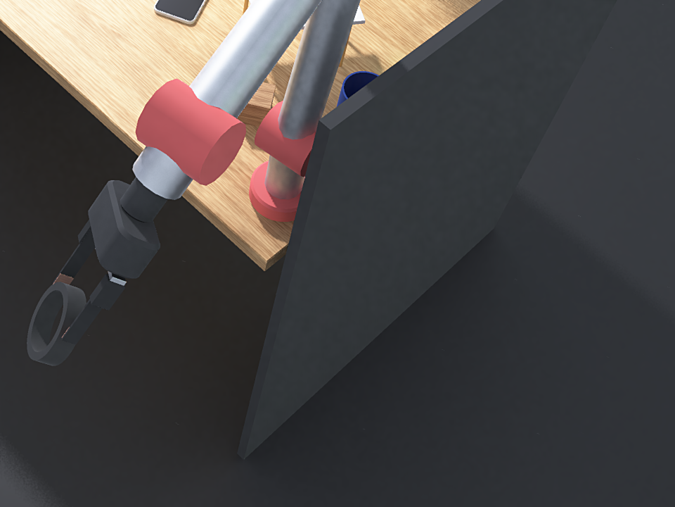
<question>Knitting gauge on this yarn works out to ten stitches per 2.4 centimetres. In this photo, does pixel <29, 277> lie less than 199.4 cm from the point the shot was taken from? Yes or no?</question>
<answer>no</answer>
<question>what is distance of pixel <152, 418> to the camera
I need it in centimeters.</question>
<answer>225.2 cm</answer>
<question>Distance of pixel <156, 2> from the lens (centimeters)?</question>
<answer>188.8 cm</answer>
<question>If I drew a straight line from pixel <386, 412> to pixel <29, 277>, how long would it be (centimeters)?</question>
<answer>86.3 cm</answer>
